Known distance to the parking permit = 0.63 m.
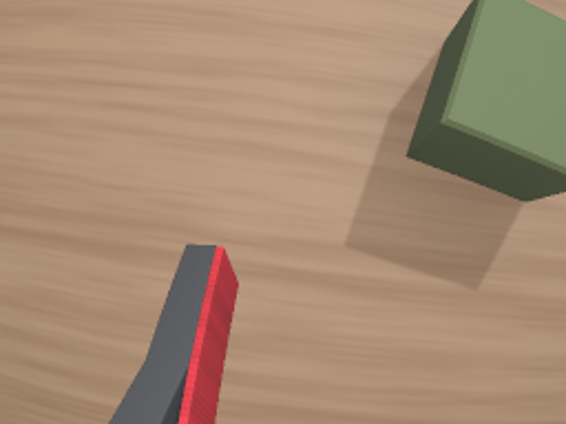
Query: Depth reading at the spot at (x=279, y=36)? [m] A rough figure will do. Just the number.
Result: 0.19
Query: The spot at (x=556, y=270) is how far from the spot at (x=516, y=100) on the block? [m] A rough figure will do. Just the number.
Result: 0.08
